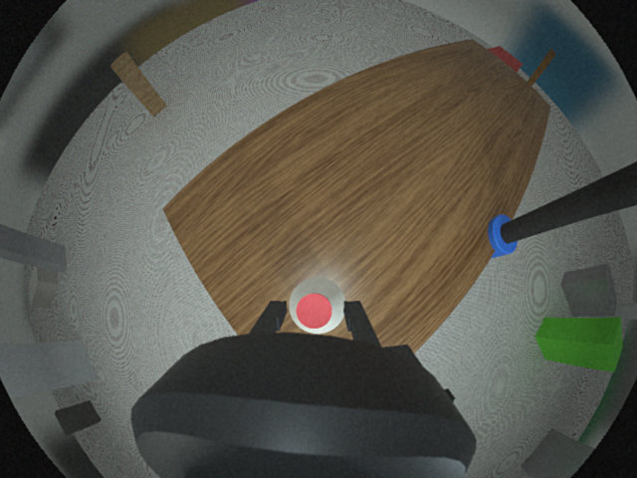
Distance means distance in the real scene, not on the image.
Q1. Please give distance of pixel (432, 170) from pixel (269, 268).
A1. 390 millimeters

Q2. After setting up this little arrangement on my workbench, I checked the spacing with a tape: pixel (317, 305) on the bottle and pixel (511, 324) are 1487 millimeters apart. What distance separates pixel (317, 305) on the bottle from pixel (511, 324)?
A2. 1487 millimeters

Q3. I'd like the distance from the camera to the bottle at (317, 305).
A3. 173 millimeters

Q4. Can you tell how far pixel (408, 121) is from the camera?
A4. 439 millimeters

